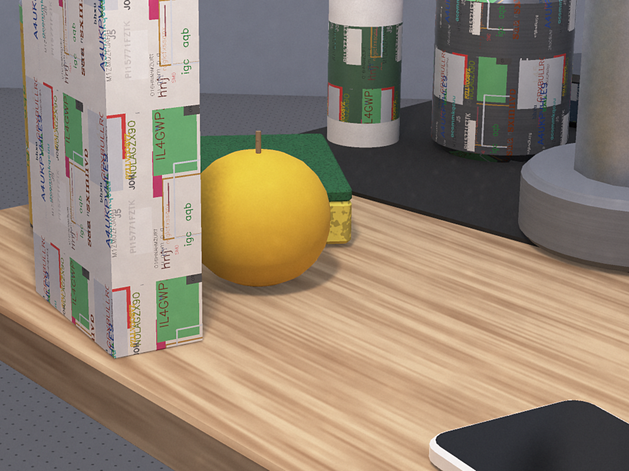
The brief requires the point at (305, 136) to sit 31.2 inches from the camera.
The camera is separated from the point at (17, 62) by 161.4 inches.
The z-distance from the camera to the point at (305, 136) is 33.2 inches.
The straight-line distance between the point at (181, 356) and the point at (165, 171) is 3.1 inches.
